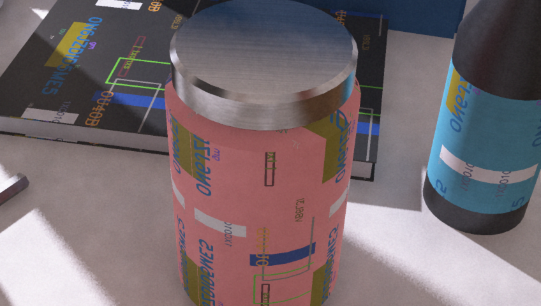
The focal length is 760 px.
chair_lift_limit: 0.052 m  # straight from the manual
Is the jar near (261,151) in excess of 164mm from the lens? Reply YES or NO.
YES.
